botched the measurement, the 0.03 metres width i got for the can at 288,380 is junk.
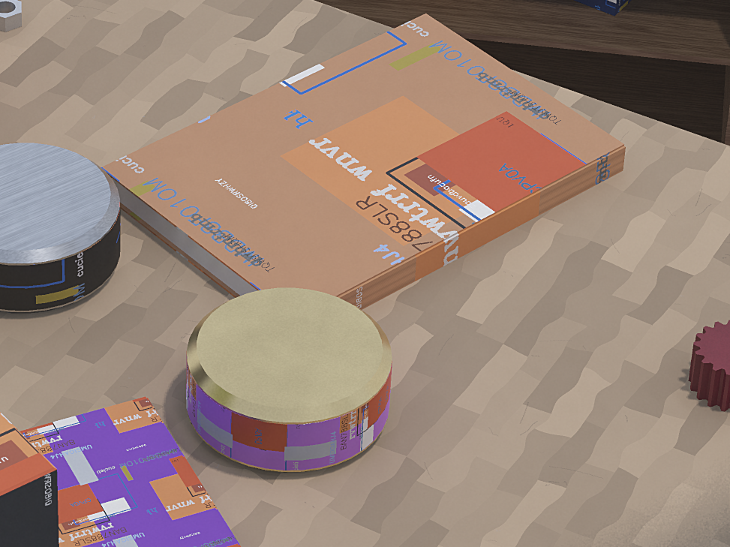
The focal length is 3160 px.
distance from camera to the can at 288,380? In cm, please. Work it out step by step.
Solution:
True span ≈ 8.4 cm
Endpoints: (186, 380), (390, 380)
Span in the image = 390 - 186 = 204 px
Distance = focal length × true span / span in the image = 3160 × 8.4 / 204 = 130.1 cm
